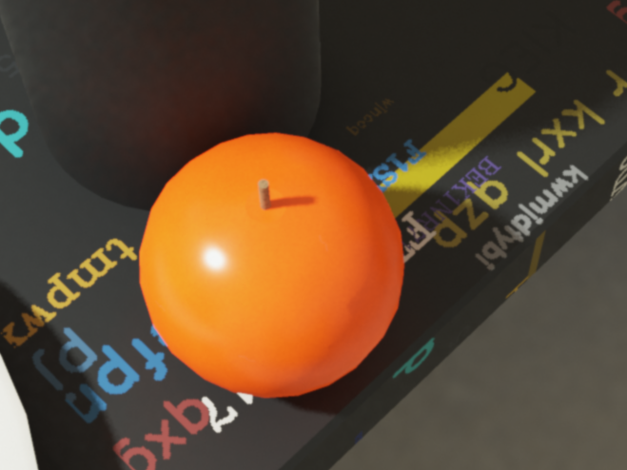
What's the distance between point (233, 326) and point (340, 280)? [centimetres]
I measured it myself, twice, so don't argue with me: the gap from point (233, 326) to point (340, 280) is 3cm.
3 cm
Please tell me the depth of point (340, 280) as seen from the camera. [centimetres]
38.2 cm
